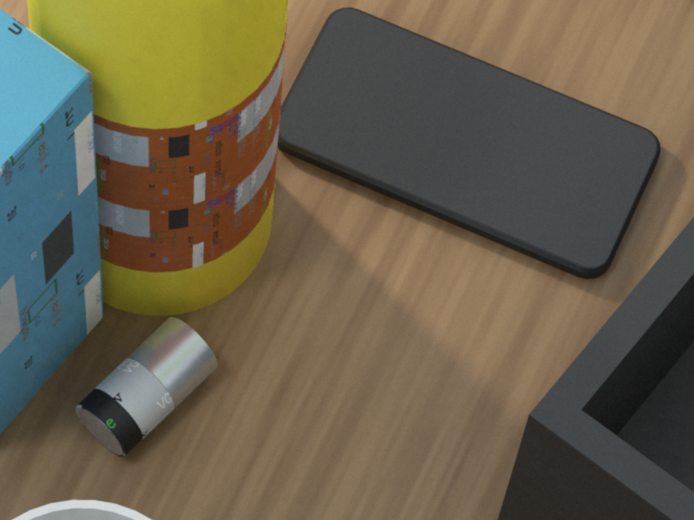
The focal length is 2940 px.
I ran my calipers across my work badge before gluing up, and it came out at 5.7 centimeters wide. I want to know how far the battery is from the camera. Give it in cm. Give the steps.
Physical span ≈ 2.5 cm
Opposite edges: (123, 361), (171, 411)
Apparent span = √((171 − 123)² + (411 − 361)²) = 69 px
Distance = focal length × physical span / apparent span = 2940 × 2.5 / 69 = 106.5 cm
